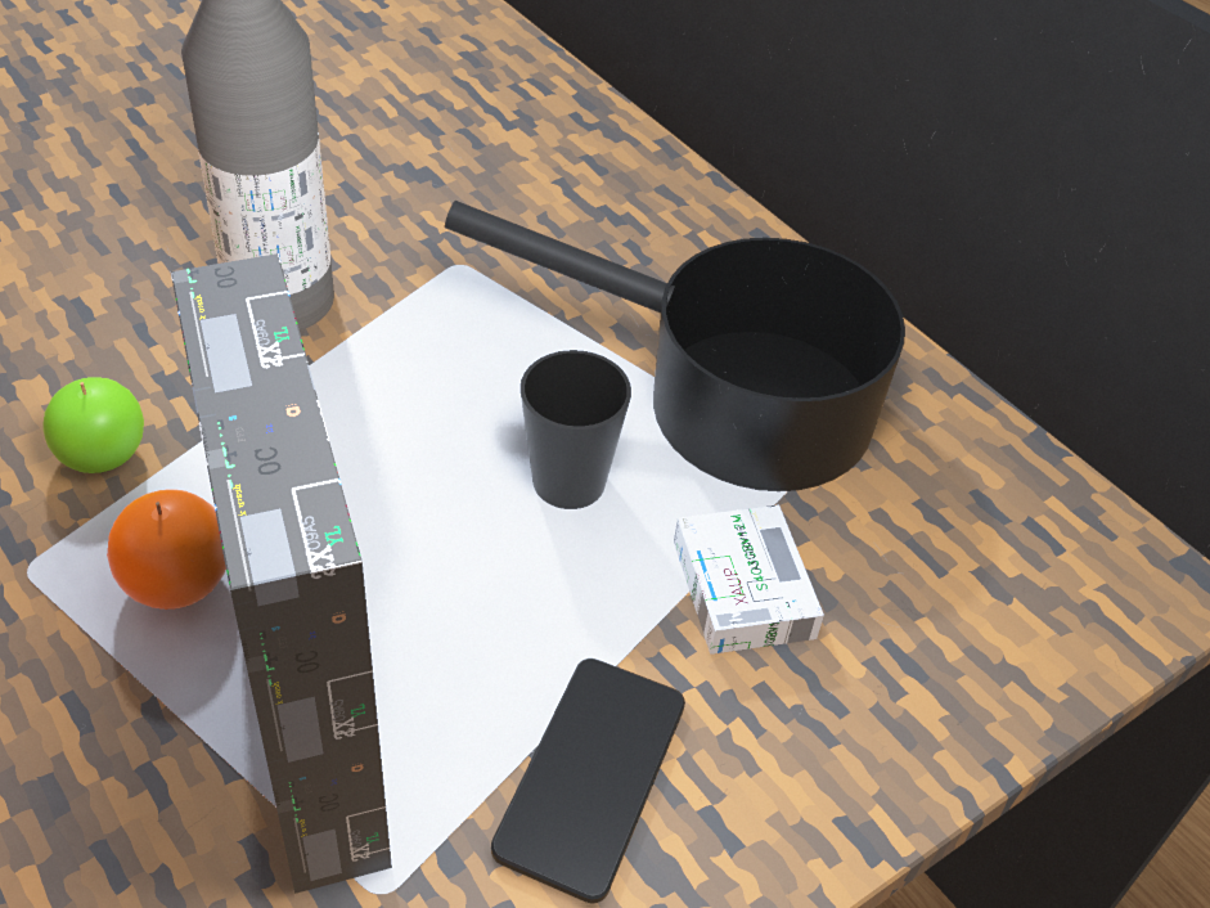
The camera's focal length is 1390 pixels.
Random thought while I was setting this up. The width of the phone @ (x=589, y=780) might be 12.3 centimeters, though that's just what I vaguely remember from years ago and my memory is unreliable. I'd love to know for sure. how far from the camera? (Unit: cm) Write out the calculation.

Actual size ~ 7.1 cm
Opposite edges: (534, 754), (646, 802)
Apparent size = sqrt((646 - 534)**2 + (802 - 754)**2) = 122 px
Distance = focal length * actual size / apparent size = 1390 * 7.1 / 122 = 80.9 cm
